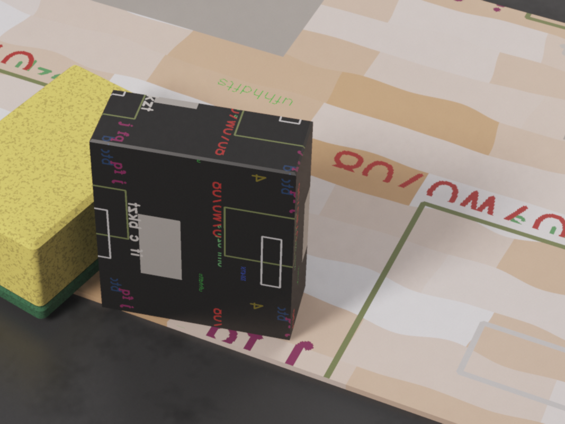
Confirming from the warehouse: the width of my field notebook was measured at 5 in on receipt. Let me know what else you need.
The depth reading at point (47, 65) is 29 in.
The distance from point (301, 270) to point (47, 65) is 7 in.
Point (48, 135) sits 25 in from the camera.
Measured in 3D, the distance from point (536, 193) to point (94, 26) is 9 in.
